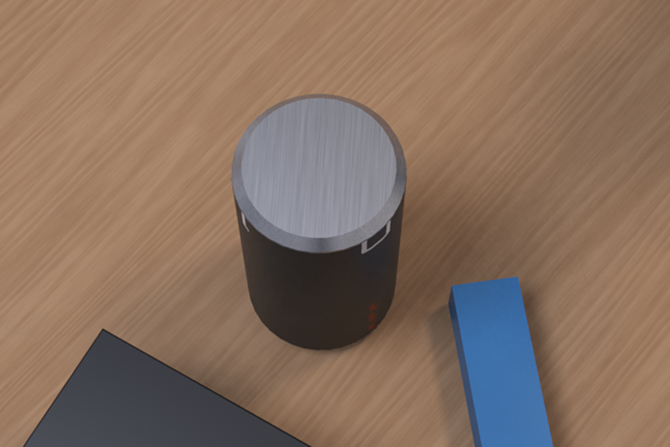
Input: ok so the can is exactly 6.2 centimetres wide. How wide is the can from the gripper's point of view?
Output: No need to estimate: it's 6.2 centimetres.
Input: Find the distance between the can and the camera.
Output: 54 centimetres.
